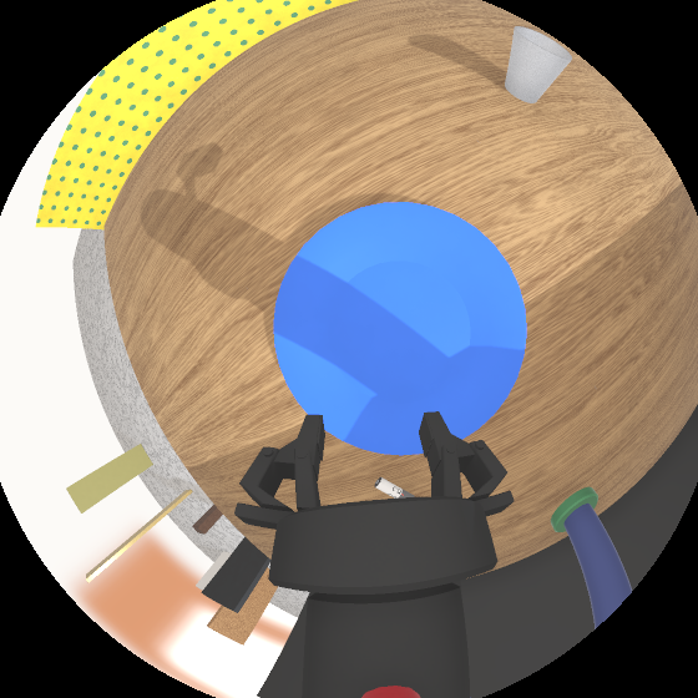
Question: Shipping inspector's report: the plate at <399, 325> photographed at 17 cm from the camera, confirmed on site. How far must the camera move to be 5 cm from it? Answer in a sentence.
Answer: Going by the figure you gave, it's 12 cm.

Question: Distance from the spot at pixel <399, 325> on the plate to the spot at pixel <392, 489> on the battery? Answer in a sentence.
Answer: I get 15.4 cm.

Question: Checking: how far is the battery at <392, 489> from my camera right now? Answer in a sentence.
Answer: That's 19.4 cm.

